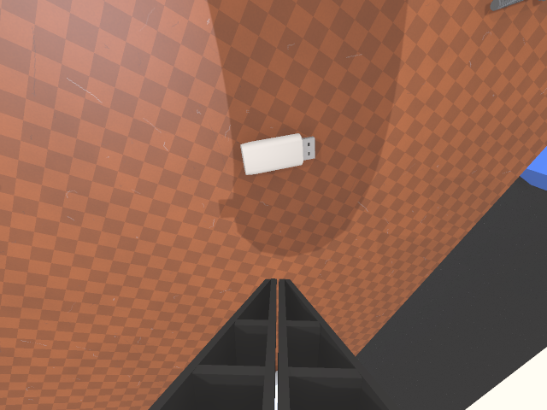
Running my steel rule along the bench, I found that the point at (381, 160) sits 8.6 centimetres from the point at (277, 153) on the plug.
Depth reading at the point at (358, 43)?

14.4 centimetres.

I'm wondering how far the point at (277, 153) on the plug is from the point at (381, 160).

8.6 centimetres.

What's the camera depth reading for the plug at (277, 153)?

15.5 centimetres.

